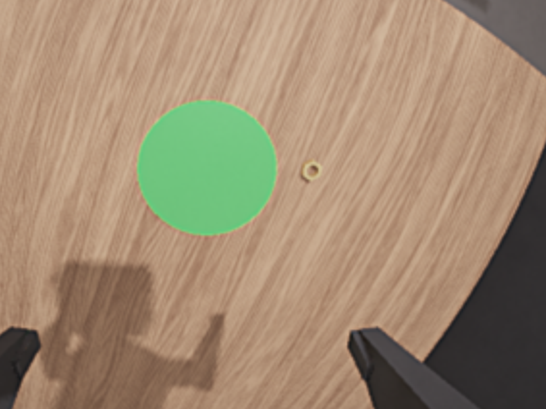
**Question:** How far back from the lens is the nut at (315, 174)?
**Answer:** approx. 28.4 centimeters

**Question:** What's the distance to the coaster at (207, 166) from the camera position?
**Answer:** approx. 26.9 centimeters

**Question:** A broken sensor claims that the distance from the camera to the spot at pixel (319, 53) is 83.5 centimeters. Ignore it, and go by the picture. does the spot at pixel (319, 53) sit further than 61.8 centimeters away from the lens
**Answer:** no

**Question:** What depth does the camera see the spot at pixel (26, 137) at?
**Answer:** approx. 24.3 centimeters

